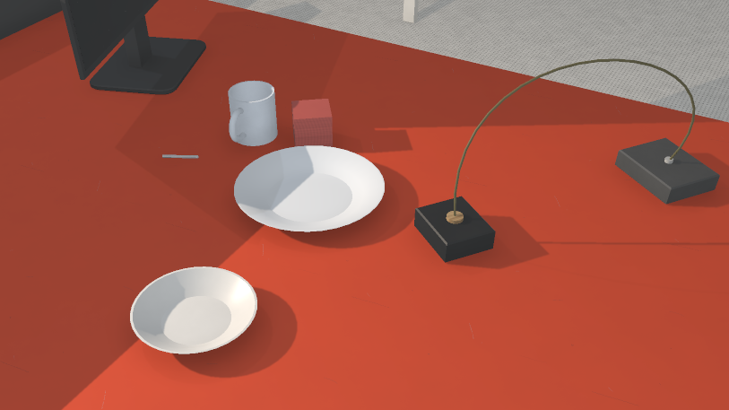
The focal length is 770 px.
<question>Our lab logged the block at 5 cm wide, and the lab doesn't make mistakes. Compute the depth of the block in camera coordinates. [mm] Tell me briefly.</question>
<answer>Along the camera's viewing axis, the block is 993 millimeters out.</answer>
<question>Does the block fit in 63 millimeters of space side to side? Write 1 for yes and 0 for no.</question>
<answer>1</answer>
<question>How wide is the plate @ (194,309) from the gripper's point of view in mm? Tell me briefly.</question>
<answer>Edge to edge, the plate @ (194,309) spans 127 millimeters.</answer>
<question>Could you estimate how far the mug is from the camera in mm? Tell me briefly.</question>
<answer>Along the camera's viewing axis, the mug is 1004 millimeters out.</answer>
